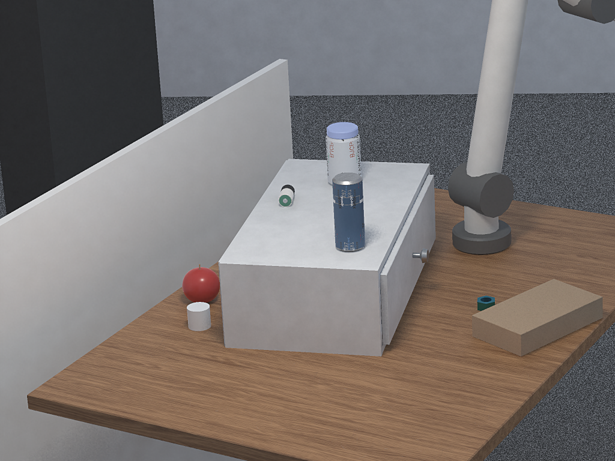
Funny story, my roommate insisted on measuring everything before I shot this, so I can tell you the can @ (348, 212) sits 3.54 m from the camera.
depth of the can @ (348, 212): 3.54 m.
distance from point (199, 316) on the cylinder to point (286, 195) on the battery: 0.29 m.
